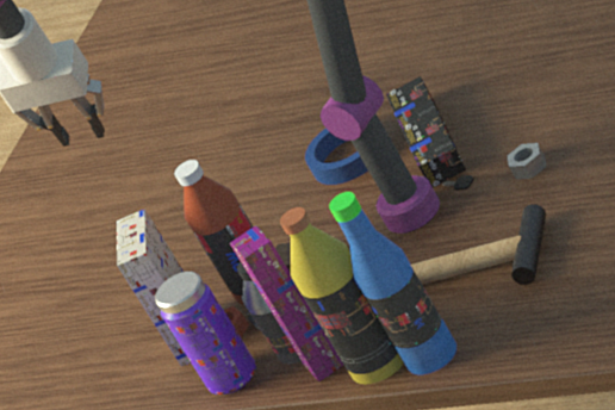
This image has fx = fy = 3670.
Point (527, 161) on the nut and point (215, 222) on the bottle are 0.4 m apart.
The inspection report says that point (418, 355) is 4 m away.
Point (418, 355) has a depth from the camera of 4 m.
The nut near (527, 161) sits 4.2 m from the camera.
